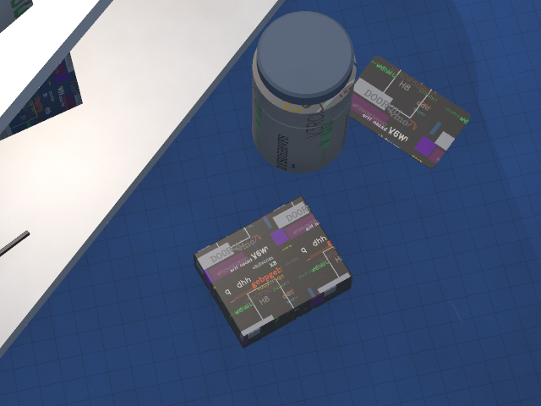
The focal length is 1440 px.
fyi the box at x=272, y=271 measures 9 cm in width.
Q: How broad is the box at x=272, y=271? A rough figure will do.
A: The stated value is 9 cm.
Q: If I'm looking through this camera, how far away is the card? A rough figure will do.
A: 107 cm.
